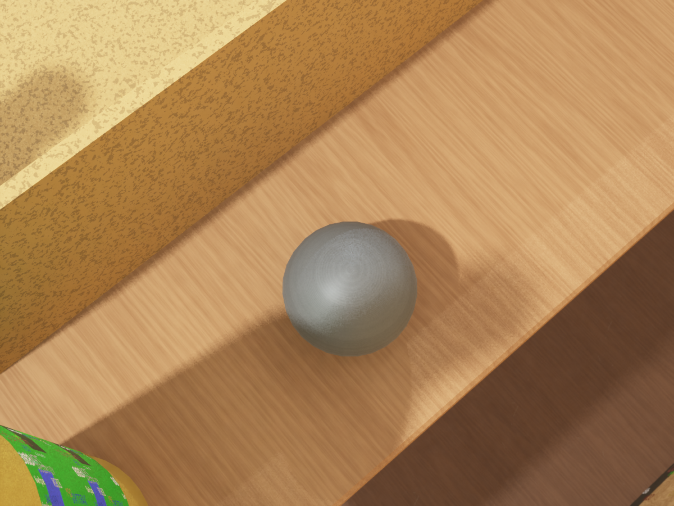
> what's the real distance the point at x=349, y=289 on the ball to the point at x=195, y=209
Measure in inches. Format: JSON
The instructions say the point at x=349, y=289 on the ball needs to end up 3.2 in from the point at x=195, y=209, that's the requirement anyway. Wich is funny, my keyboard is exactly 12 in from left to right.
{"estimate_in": 3.7}
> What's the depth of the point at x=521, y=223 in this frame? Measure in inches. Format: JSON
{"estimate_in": 16.5}
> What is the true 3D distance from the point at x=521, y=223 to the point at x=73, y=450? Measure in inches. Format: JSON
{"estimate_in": 8.7}
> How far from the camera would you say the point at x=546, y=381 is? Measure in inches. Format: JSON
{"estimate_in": 40.9}
